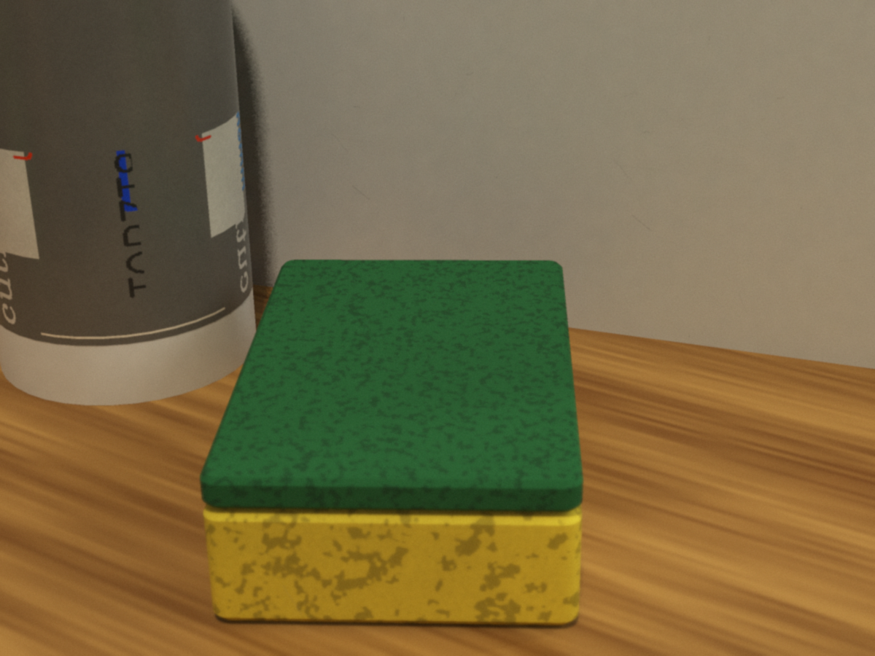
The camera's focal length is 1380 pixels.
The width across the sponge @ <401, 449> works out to 63 mm.
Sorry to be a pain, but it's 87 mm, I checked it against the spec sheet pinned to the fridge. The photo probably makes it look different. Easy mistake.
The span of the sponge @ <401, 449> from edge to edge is 87 mm.
